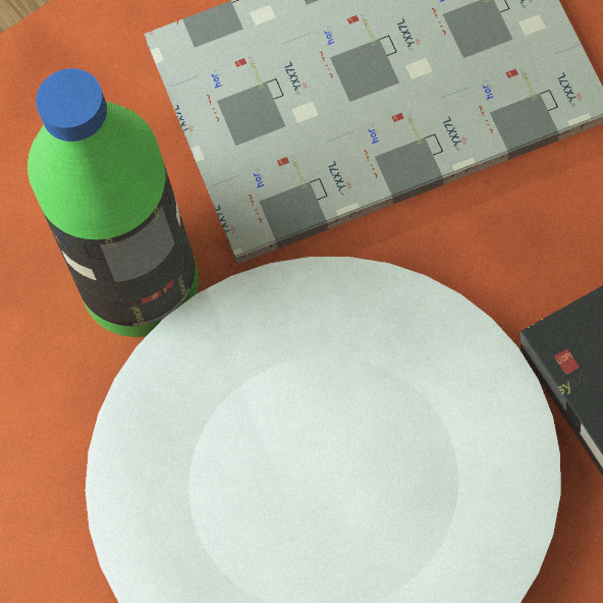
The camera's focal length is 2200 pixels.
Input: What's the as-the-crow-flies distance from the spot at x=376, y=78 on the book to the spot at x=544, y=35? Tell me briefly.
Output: 9 centimeters or so.
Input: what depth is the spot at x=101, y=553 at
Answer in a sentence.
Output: Its depth is about 109 centimeters.
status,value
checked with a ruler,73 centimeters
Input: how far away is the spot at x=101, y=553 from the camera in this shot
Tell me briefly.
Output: 73 centimeters, as you mentioned.
